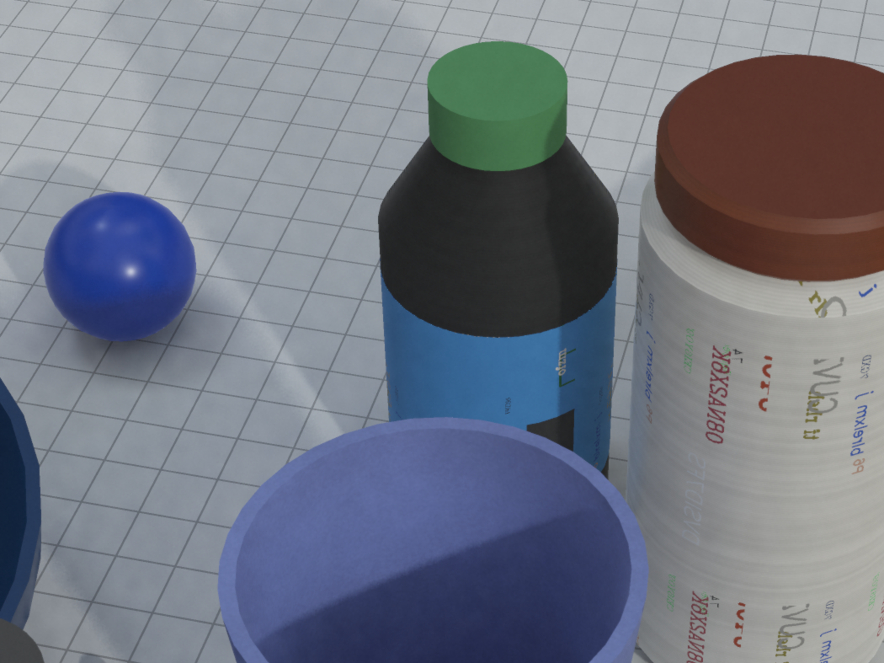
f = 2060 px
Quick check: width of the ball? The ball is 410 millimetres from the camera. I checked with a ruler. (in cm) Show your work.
Depth ≈ 41.0 cm, as given
Endpoints: (44, 266), (195, 266)
Apparent span = 195 − 44 = 151 px
True span = depth × apparent span ÷ focal length = 41.0 × 151 ÷ 2060 = 3.0 cm
